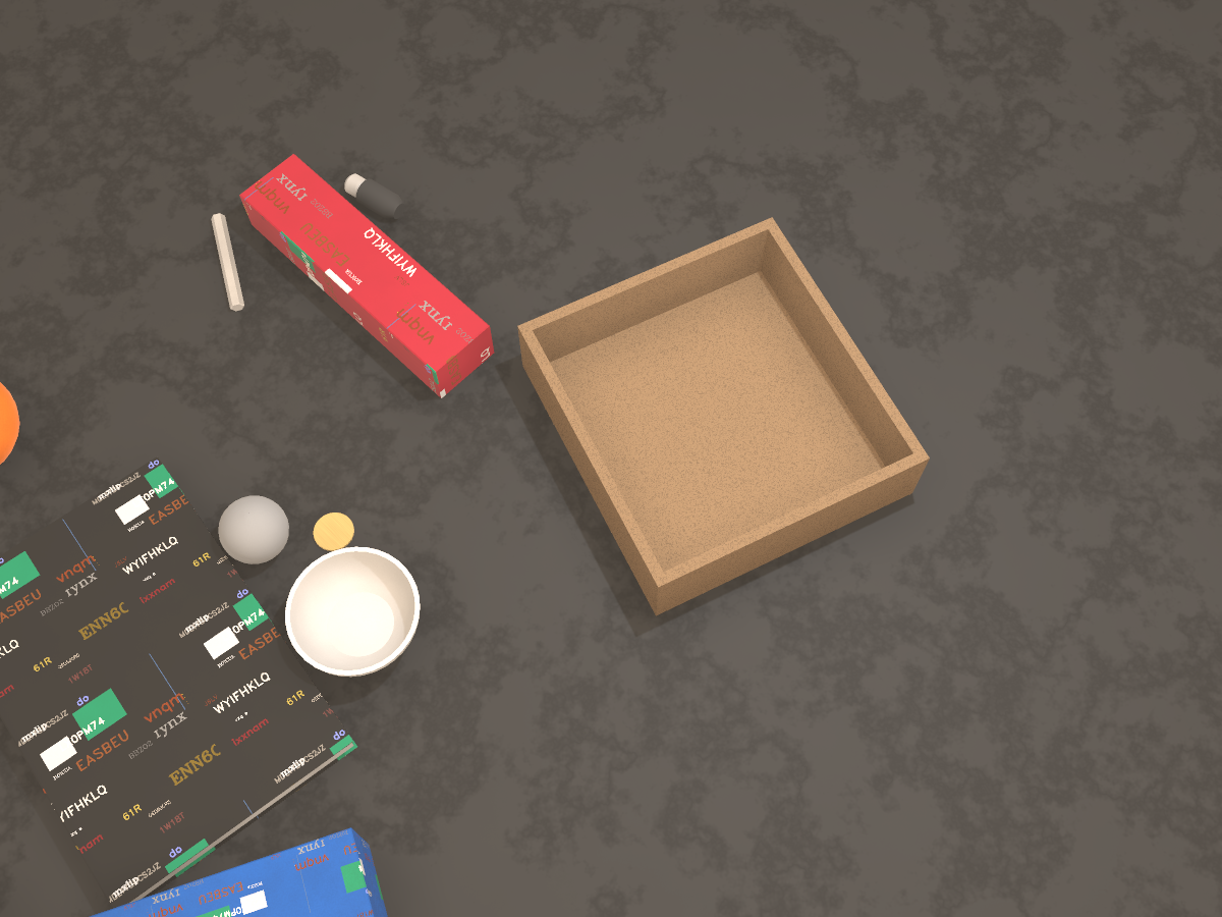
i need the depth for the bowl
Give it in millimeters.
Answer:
851 millimetres
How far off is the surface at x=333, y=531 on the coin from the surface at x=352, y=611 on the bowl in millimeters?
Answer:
57 millimetres
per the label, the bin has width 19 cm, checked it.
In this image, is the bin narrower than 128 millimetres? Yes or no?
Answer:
no
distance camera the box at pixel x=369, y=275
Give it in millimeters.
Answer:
901 millimetres
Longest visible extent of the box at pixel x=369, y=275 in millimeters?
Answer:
200 millimetres
